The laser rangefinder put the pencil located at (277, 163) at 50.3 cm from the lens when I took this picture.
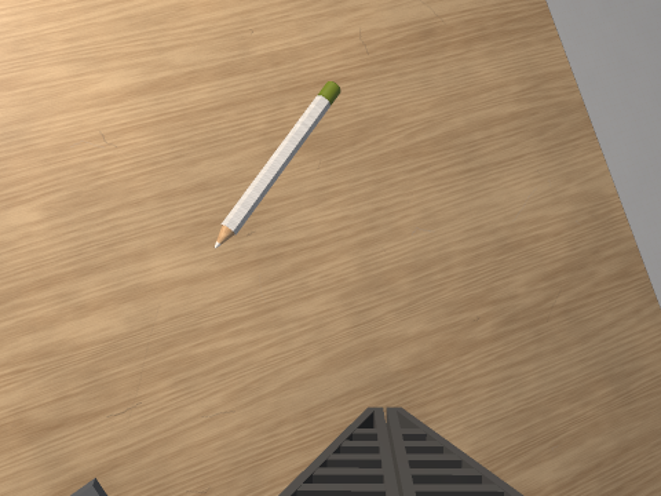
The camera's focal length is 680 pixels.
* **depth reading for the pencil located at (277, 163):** 50.3 cm
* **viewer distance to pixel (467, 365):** 53.4 cm
